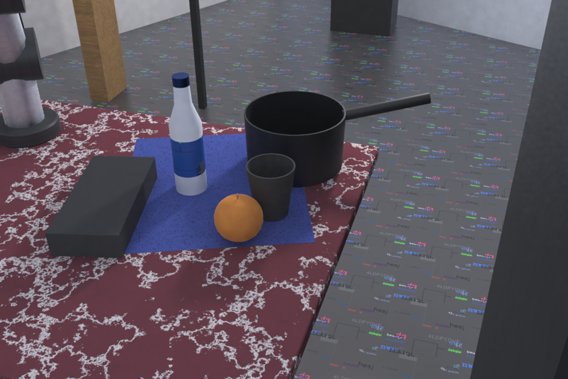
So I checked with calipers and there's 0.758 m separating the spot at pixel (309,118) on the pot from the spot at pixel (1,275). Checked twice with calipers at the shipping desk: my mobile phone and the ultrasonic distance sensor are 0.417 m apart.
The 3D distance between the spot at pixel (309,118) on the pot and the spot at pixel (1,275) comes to 0.758 m.
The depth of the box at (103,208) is 1.246 m.
